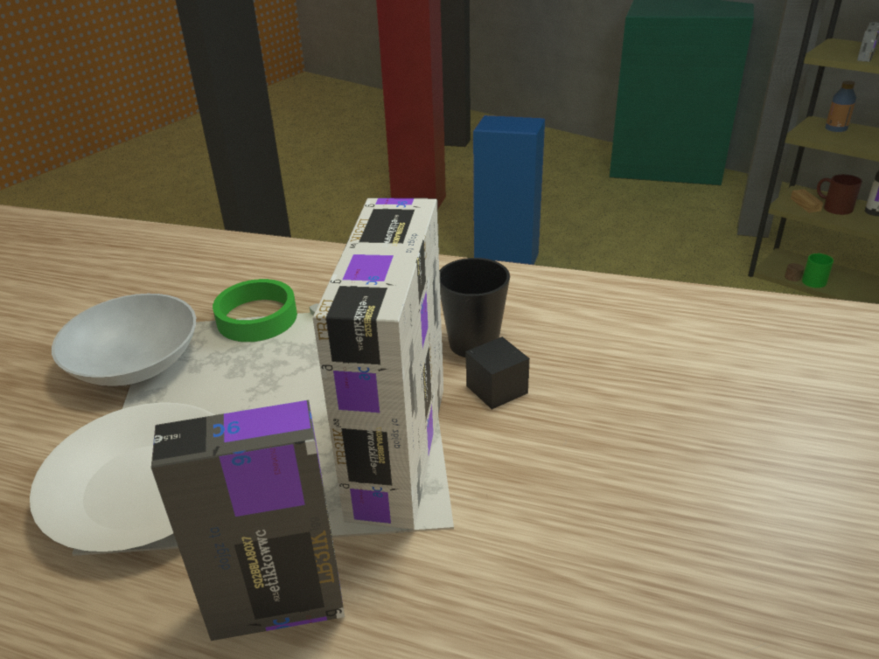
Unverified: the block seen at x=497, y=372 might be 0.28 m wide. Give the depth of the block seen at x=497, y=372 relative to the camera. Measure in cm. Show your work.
Actual span ≈ 6.6 cm
Edges: (466, 385), (529, 358)
Apparent span = √((529 − 466)² + (385 − 358)²) = 69 px
Focal length ≈ 790 px
Depth = focal length × actual span ÷ apparent span = 790 × 6.6 ÷ 69 = 75.6 cm
